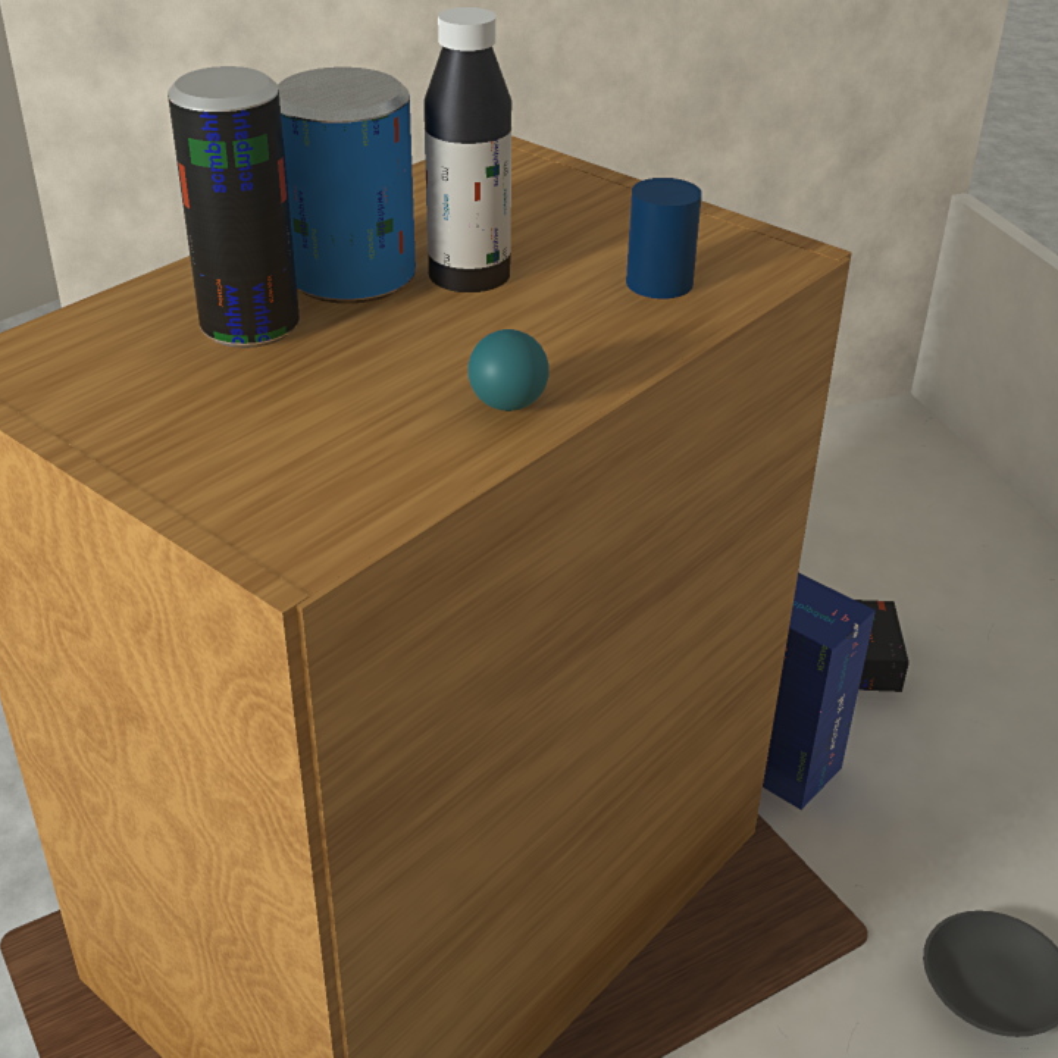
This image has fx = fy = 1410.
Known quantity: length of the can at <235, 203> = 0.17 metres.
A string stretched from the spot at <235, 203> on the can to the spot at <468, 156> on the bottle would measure 0.161 metres.
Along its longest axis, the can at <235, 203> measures 0.17 metres.
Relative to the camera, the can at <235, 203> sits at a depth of 0.847 metres.
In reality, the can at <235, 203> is 0.064 metres wide.
